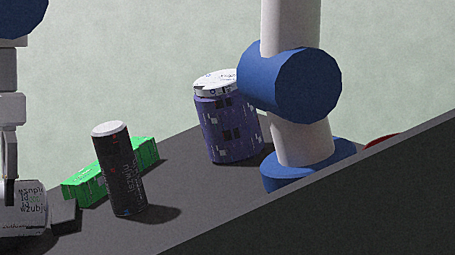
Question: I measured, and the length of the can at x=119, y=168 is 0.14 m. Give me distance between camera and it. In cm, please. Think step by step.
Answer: True size = 14.0 cm (your figure)
Edge pixels: (106, 122), (132, 215)
Size in the image = √((132 - 106)² + (215 - 122)²) = 97 px
Focal length ≈ 1650 px
Depth = focal length × true size / size in the image = 1650 × 14.0 / 97 = 238.1 cm
